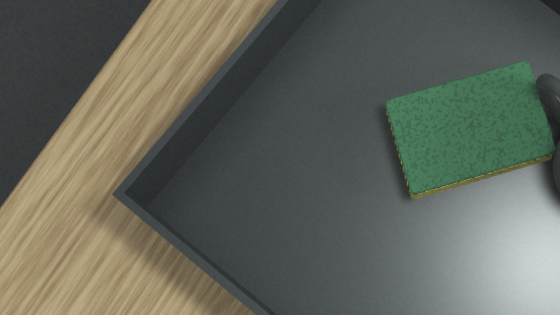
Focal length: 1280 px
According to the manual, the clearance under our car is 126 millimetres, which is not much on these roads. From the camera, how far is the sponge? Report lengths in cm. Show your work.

Real size ~ 7.0 cm
Edge pixels: (456, 79), (485, 178)
Apparent size = sqrt((485 - 456)**2 + (178 - 79)**2) = 103 px
Distance = focal length * real size / apparent size = 1280 * 7.0 / 103 = 87.0 cm
